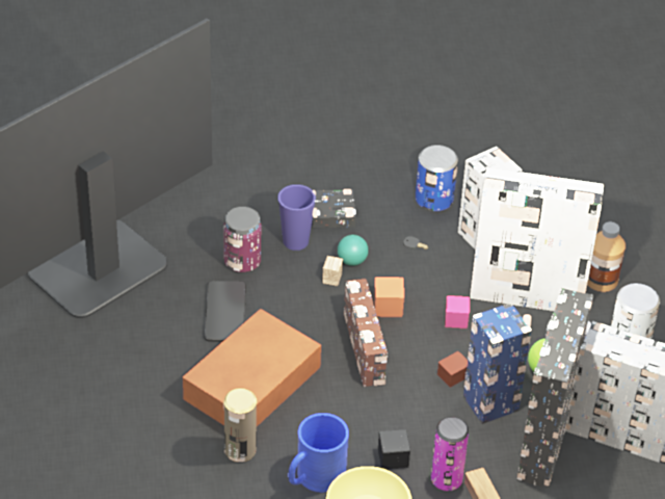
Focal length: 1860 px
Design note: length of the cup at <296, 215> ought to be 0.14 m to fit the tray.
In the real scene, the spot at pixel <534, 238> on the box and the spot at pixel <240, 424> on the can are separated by 0.64 m, point to point.
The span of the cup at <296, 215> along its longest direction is 0.12 m.
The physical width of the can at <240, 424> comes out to 0.05 m.
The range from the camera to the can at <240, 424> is 3.06 m.
